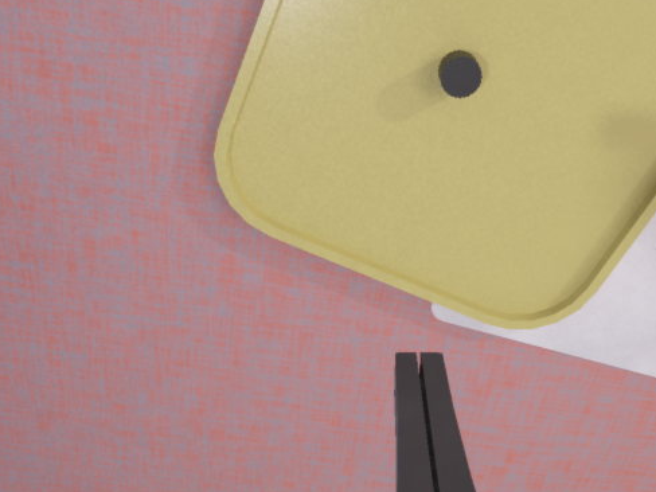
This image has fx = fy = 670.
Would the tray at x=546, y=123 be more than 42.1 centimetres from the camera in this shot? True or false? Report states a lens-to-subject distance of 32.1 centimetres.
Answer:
False.
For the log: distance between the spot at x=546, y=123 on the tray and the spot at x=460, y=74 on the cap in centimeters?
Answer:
5.4
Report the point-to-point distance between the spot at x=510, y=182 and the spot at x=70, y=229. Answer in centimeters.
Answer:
23.8
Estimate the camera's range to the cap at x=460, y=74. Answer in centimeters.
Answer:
30
